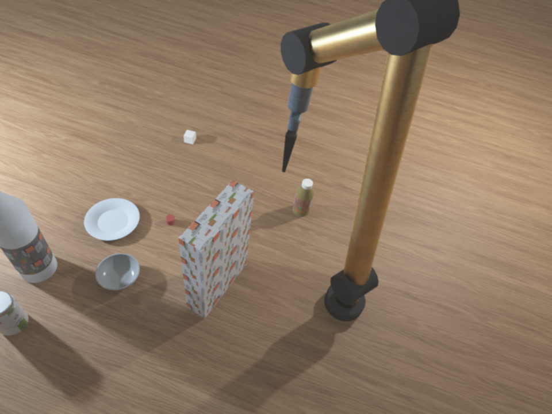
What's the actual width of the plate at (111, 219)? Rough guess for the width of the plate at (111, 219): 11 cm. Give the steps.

Depth ≈ 120.1 cm
Edge pixels: (85, 228), (137, 210)
Apparent span = √((137 - 85)² + (228 - 210)²) = 55 px
Focal length ≈ 430 px
Physical span = depth × apparent span / focal length = 120.1 × 55 / 430 = 15.4 cm
